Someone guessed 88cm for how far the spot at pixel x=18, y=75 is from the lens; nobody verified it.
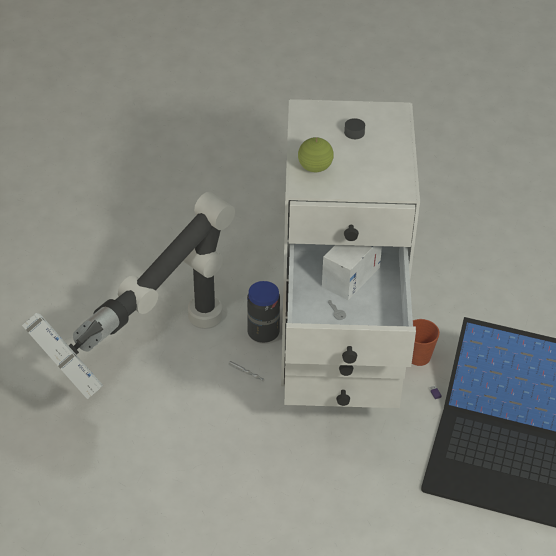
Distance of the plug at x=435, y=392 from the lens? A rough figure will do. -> 263cm.
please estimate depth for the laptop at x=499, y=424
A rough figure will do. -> 257cm.
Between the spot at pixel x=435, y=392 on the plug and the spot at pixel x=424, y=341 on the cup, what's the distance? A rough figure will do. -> 13cm.
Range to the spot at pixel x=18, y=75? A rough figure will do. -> 343cm.
